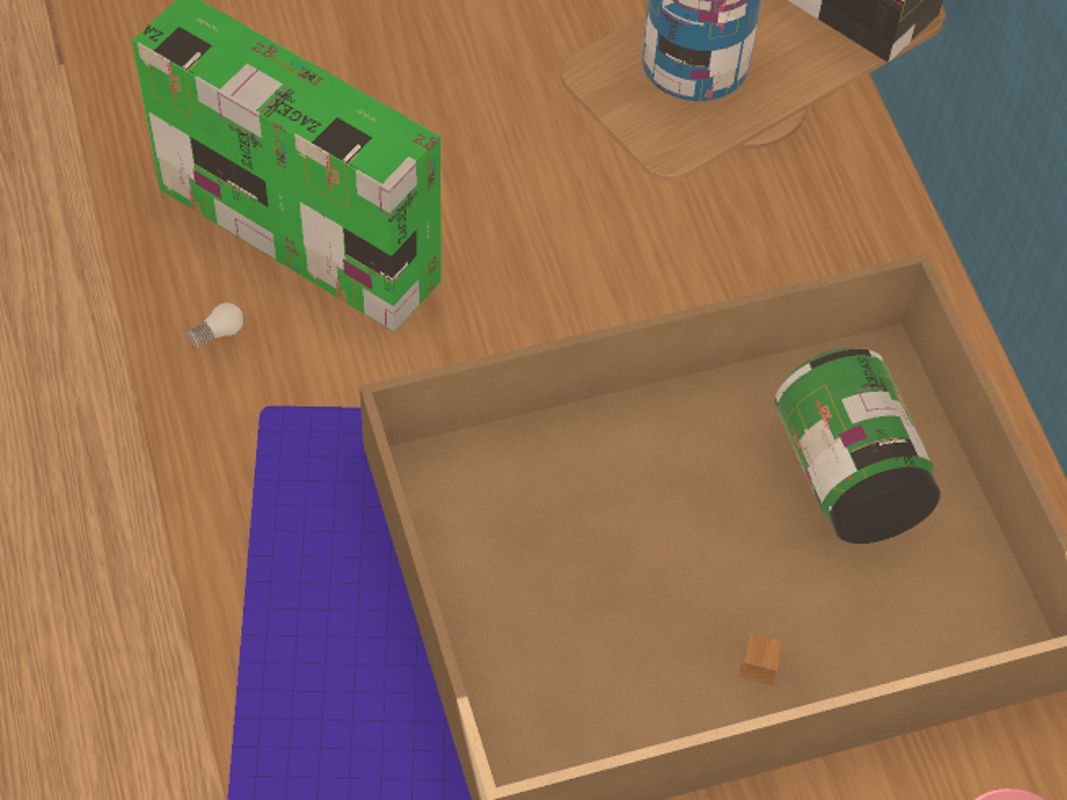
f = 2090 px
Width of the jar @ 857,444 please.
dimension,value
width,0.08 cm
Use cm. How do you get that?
0.08 cm can't be right, so I'll go by the picture.
Depth ≈ 136.2 cm
Edges: (805, 469), (911, 419)
Size in pixels = sqrt((911 - 805)^2 + (469 - 419)^2) = 117 px
Physical size = depth * size in pixels / focal length = 136.2 * 117 / 2090 = 7.6 cm
